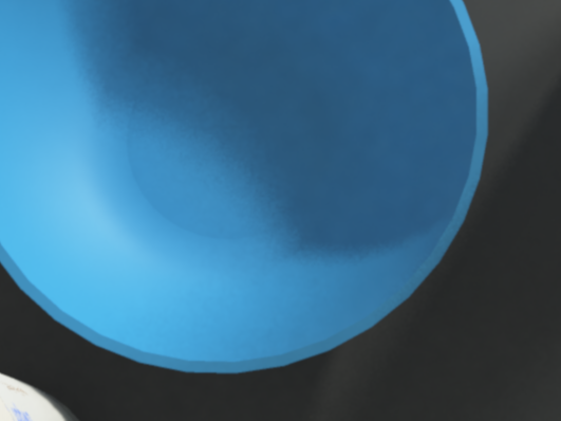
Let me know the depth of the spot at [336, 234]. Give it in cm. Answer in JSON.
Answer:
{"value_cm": 41.3}
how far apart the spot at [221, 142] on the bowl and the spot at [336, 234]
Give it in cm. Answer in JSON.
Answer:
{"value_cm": 4.5}
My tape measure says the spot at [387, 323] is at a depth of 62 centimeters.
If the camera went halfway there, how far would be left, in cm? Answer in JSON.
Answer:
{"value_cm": 31}
